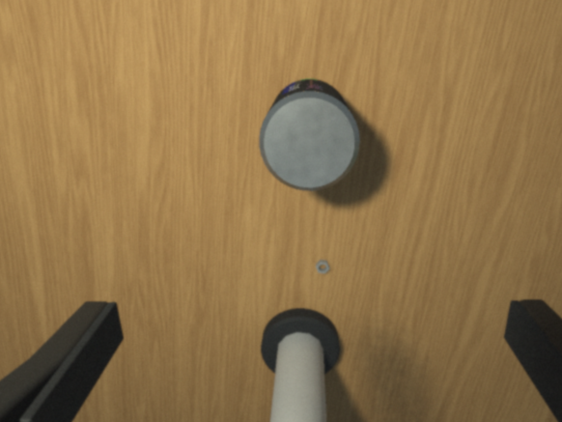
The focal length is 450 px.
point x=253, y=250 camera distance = 0.486m
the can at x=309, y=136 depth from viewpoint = 0.328m
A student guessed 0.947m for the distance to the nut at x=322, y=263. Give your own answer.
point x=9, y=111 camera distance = 0.448m
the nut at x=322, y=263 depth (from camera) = 0.479m
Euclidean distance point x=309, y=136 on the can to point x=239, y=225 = 0.176m
